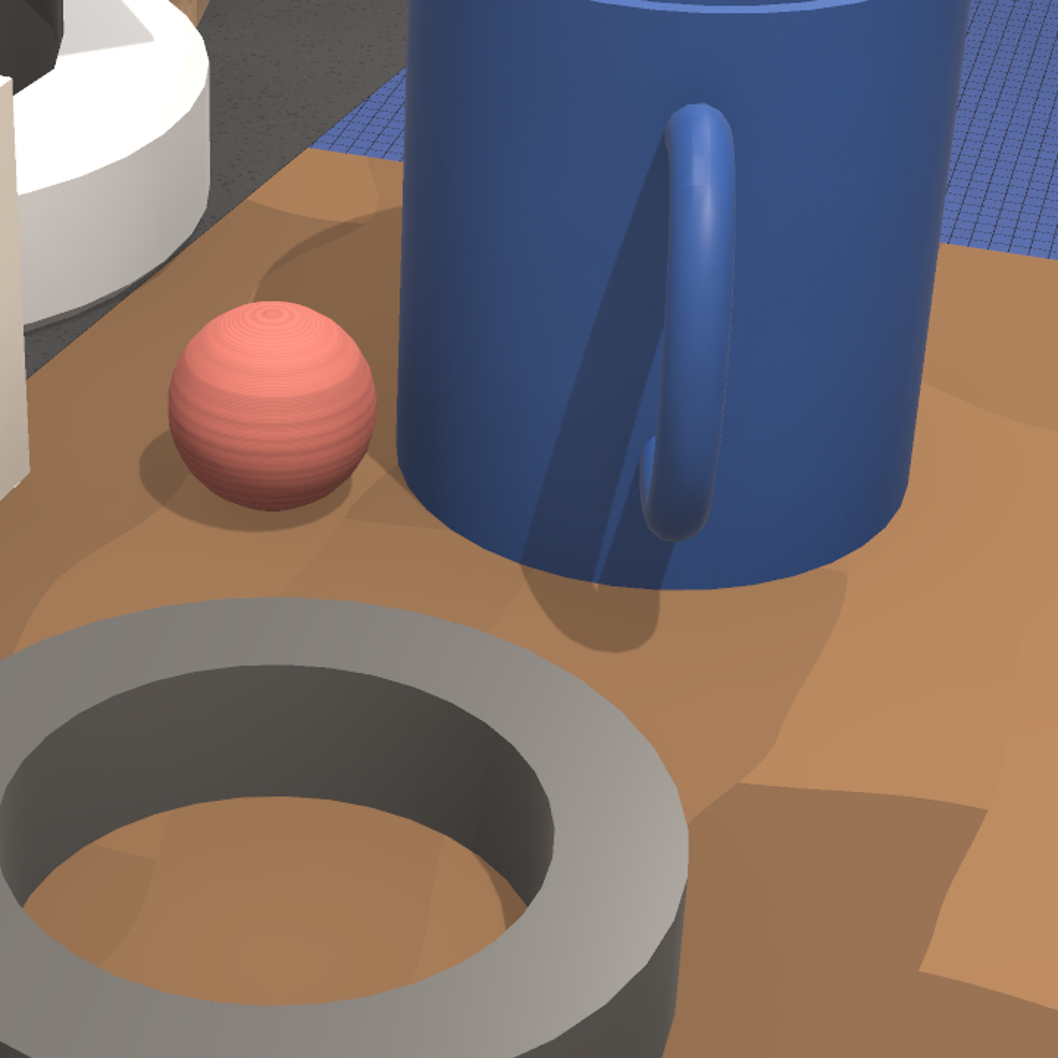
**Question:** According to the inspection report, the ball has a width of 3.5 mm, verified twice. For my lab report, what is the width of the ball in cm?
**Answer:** About 3.5 cm, going by the photo. Is 3.5 mm a typo?

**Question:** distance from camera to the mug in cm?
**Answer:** 48.7 cm

